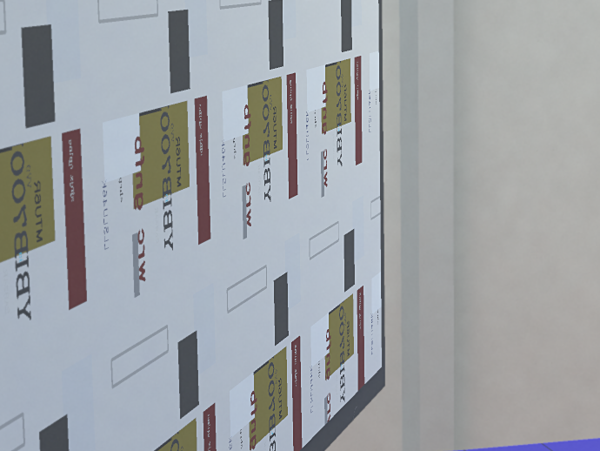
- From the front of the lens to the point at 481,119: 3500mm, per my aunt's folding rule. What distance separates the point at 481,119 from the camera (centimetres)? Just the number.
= 350
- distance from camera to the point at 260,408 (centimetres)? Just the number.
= 70
